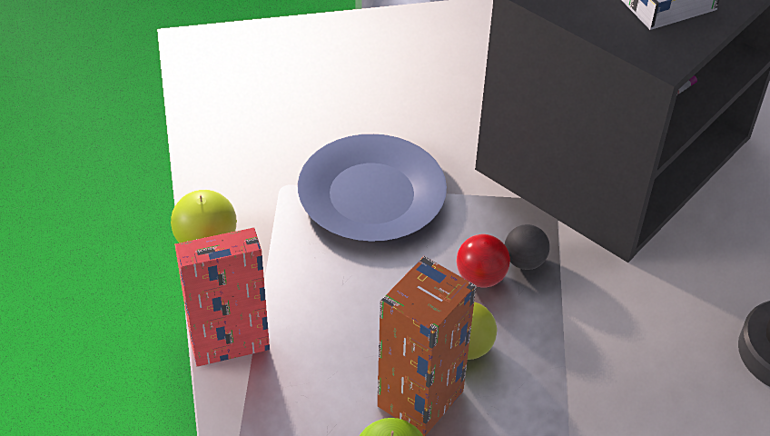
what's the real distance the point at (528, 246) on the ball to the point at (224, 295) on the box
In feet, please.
1.3 ft
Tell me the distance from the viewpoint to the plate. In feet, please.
5.3 ft
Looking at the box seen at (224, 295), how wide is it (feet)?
0.3 ft
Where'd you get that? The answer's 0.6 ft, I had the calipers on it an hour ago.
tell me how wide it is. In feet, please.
0.6 ft
